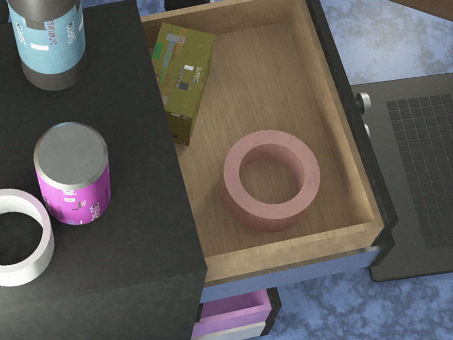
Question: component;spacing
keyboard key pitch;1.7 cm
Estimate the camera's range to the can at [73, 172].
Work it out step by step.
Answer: Actual size ≈ 7.0 cm
Edge pixels: (37, 176), (108, 171)
Size in the image = sqrt((108 - 37)^2 + (176 - 171)^2) = 71 px
Focal length ≈ 940 px
Distance = focal length * actual size / size in the image = 940 * 7.0 / 71 = 92.7 cm
